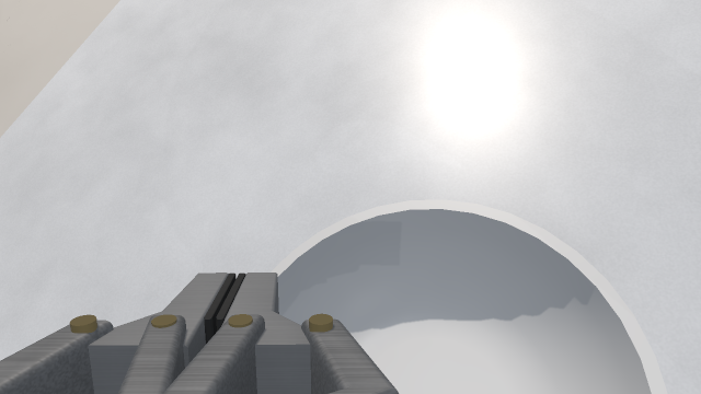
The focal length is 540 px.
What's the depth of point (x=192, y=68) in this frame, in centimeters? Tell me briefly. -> Around 25.9 cm.
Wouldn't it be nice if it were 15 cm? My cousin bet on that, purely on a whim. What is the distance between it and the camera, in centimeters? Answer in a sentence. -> That's 25.9 cm.
